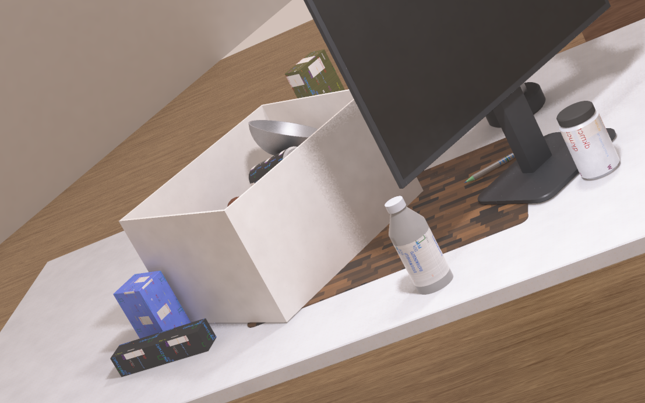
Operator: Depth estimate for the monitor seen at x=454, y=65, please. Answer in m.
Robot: 2.39 meters
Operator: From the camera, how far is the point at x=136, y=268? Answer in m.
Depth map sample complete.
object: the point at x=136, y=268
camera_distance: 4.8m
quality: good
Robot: 4.8 meters
